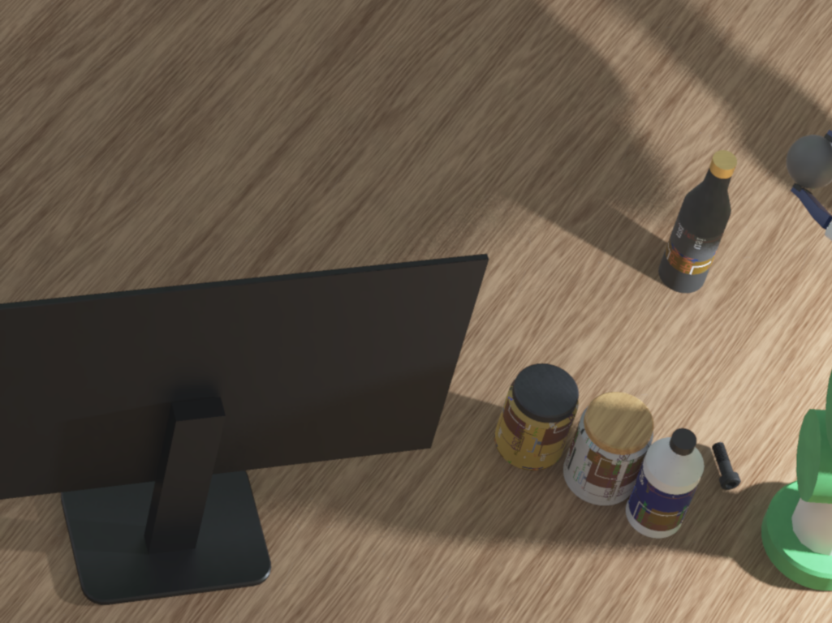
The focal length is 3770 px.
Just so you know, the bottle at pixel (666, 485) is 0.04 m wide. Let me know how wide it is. 0.04 m
